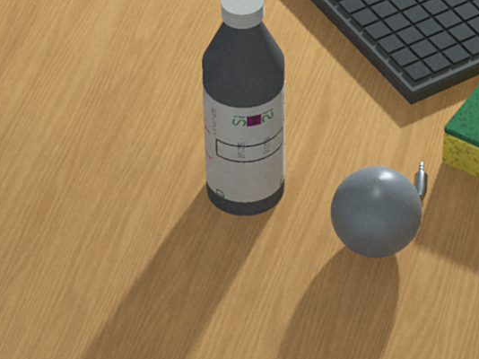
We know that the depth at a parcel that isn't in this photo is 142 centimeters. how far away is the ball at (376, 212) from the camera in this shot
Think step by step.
Real span ≈ 6.5 cm
Opposite edges: (344, 243), (408, 179)
Span in pixels = √((408 − 344)² + (243 − 179)²) = 91 px
Focal length ≈ 2000 px
Depth = focal length × real span ÷ span in pixels = 2000 × 6.5 ÷ 91 = 142.9 cm
